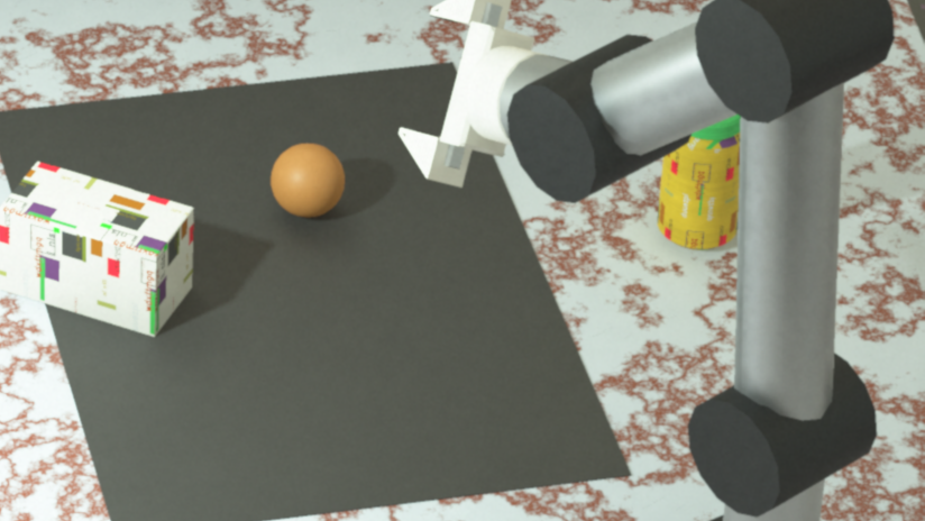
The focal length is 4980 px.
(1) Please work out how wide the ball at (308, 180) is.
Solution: 0.05 m wide.
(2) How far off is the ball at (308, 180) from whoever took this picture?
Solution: About 3.8 m.
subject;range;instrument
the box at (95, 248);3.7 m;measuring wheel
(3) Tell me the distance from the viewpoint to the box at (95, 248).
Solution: You said it's 3.7 m.
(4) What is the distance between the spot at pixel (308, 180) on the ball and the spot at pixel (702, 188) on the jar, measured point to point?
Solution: 0.3 m
